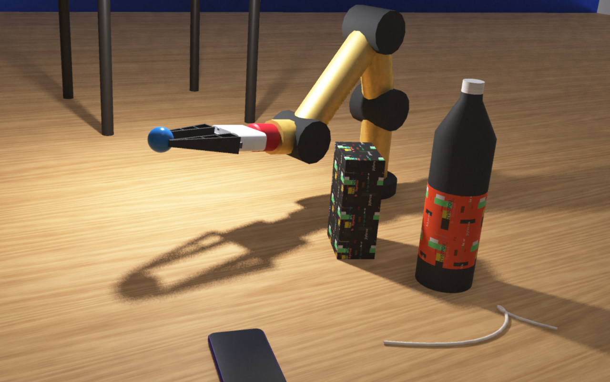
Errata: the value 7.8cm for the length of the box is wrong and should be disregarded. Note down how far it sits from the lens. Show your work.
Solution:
Actual size: about 18.9 cm
Edges: (350, 258), (361, 142)
Size in the image = sqrt((361 - 350)^2 + (258 - 142)^2) = 117 px
Focal length: about 700 px
Distance = focal length * actual size / size in the image = 700 * 18.9 / 117 = 113.1 cm
